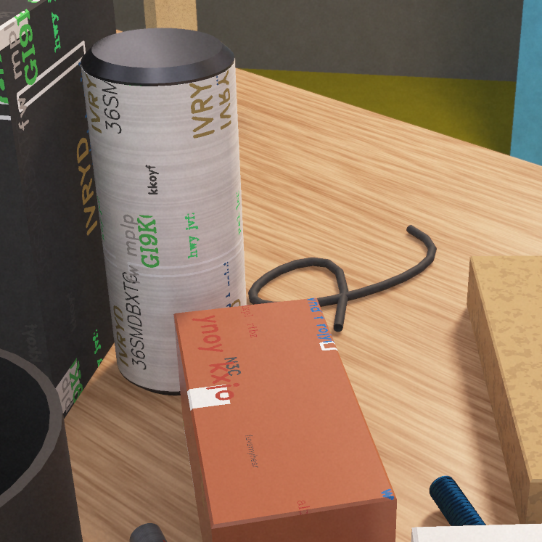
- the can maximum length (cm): 13.9
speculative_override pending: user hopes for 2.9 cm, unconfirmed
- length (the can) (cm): 13.9
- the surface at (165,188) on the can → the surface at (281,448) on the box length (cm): 11
